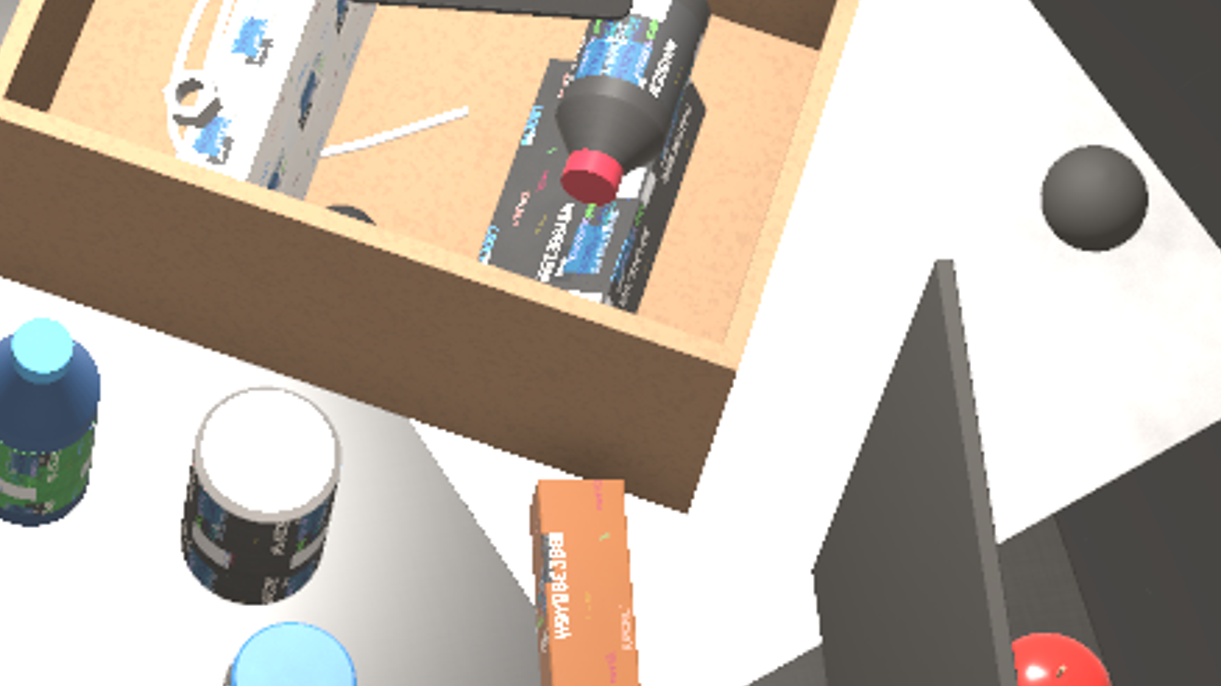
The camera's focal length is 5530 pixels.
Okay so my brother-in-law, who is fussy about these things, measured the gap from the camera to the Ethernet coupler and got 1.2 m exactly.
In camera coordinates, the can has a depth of 2.7 m.
